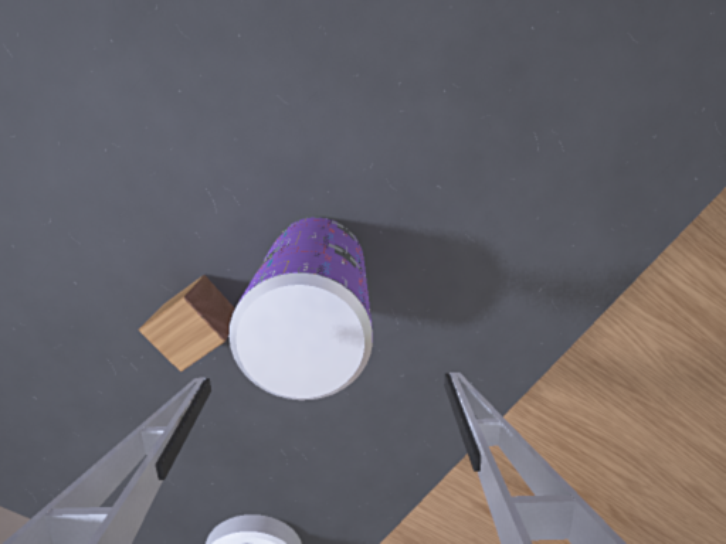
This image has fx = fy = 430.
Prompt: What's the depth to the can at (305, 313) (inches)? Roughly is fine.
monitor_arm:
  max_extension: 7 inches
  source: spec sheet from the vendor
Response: 7 inches.

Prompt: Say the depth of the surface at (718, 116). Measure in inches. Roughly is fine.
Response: 11 inches.

